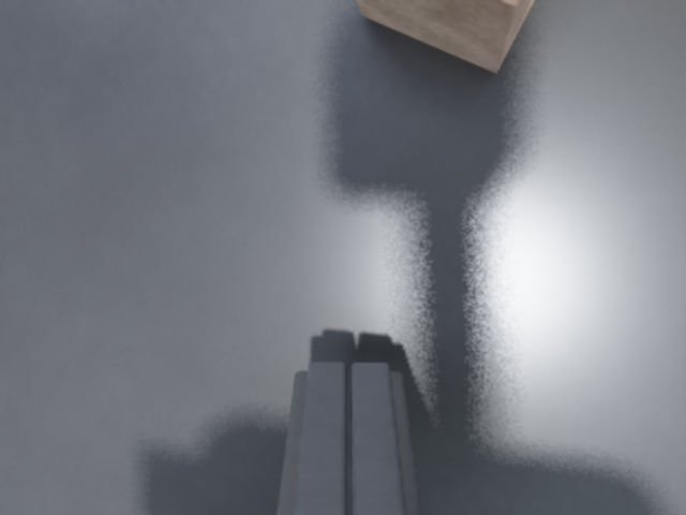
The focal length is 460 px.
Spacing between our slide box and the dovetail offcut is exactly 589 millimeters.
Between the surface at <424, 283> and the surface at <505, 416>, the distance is 34 millimeters.
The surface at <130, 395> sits 124 millimeters from the camera.
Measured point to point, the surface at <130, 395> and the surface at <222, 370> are 30 millimeters apart.
